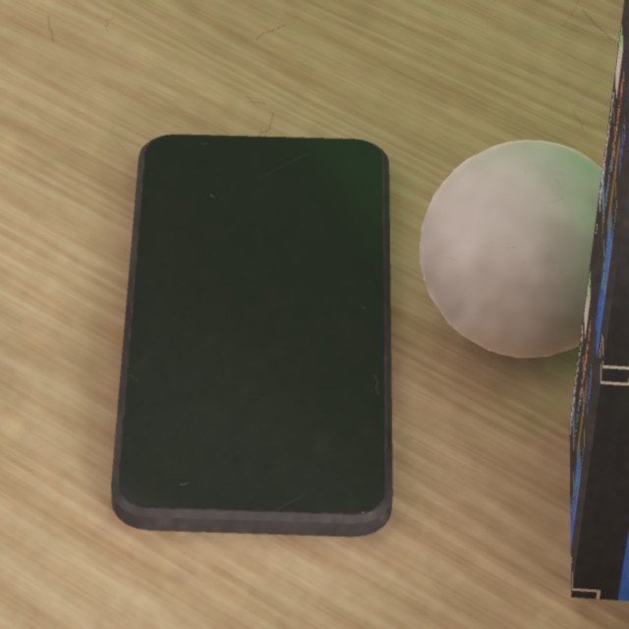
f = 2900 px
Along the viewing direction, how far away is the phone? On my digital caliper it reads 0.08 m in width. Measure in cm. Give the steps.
Real size ~ 8.0 cm (your figure)
Edge pixels: (124, 331), (390, 338)
Size in pixels = sqrt((390 - 124)**2 + (338 - 331)**2) = 266 px
Distance from the camera = focal length * real size / size in pixels = 2900 * 8.0 / 266 = 87.2 cm
